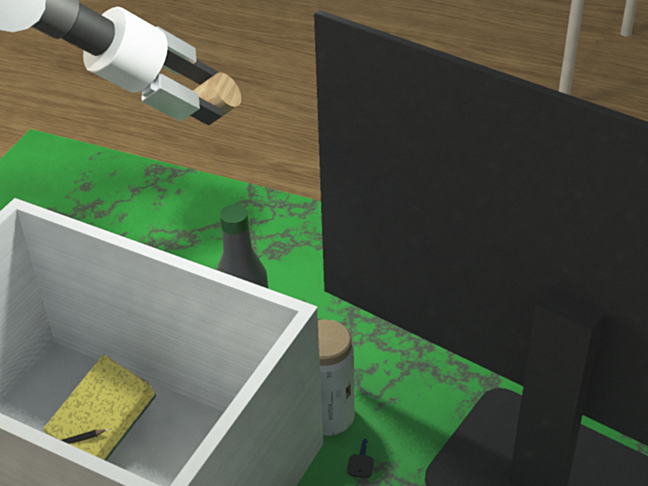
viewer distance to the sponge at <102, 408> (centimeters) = 118.9
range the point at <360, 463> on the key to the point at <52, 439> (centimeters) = 37.3
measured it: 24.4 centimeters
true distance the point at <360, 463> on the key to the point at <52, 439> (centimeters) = 24.4
